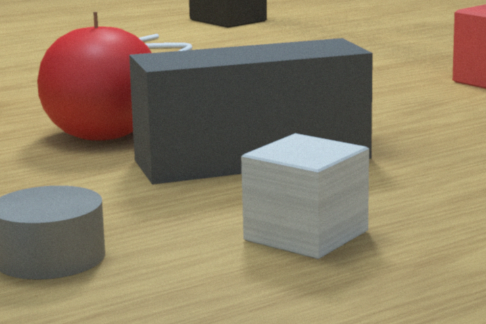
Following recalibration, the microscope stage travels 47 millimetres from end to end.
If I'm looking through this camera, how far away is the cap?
~502 millimetres.

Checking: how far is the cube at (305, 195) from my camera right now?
~523 millimetres.

